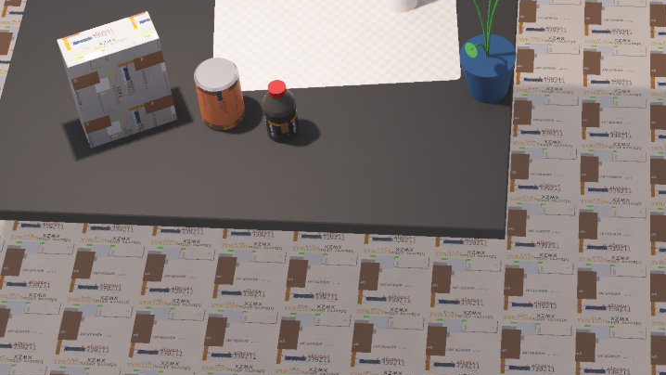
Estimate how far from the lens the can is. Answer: 3.06 m
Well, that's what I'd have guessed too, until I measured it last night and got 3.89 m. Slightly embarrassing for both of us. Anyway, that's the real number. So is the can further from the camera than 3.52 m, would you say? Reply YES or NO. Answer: YES
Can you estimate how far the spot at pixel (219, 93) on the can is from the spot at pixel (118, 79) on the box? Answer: 0.21 m
